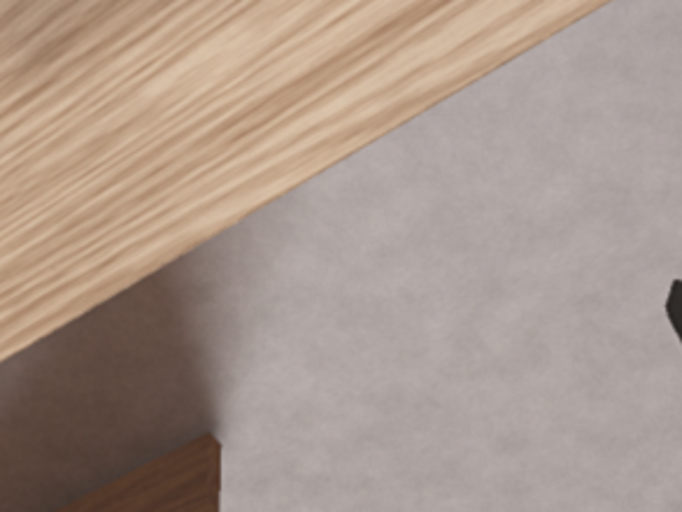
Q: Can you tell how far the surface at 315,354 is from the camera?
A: 60.5 inches
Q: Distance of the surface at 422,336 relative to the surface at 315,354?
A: 6.5 inches
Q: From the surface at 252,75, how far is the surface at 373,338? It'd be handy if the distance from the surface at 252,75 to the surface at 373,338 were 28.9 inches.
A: 51.9 inches
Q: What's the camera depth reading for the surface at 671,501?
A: 70.7 inches
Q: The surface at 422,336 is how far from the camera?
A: 60.2 inches
